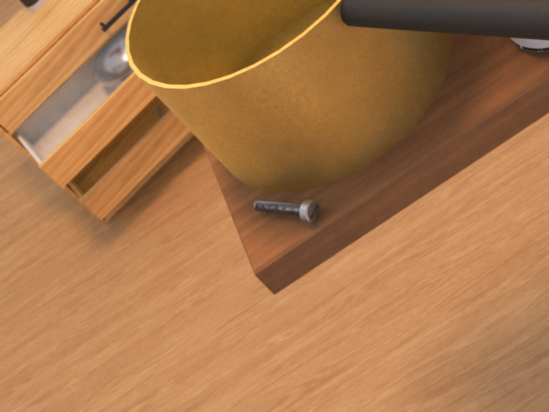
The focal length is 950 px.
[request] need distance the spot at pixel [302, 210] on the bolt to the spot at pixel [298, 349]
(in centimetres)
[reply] 124.6 centimeters.
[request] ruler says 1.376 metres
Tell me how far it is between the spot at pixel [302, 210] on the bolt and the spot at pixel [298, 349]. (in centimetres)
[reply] 137.6 centimeters.
